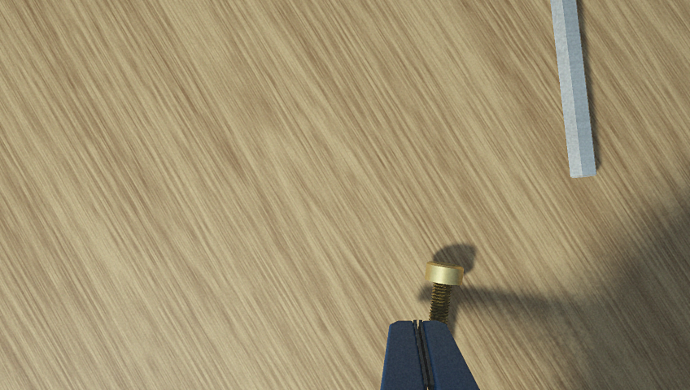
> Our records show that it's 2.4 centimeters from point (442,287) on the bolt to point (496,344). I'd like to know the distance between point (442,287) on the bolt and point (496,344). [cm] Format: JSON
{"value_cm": 2.4}
